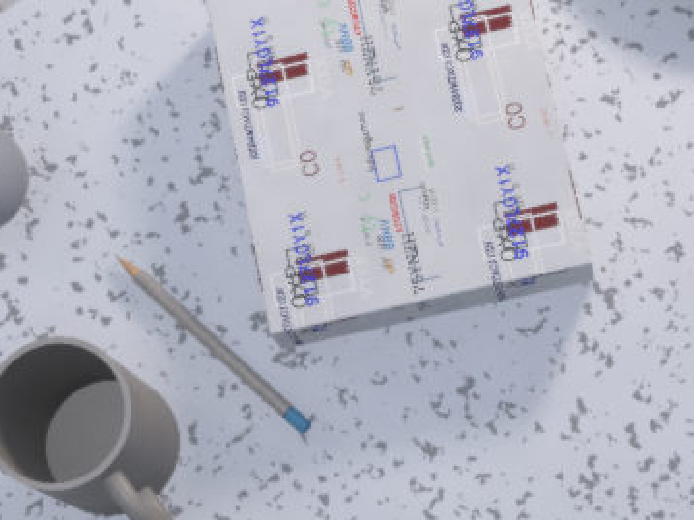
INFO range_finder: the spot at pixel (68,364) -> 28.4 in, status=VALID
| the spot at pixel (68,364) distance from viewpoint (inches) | 28.4 |
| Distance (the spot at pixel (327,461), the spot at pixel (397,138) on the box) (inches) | 4.4 |
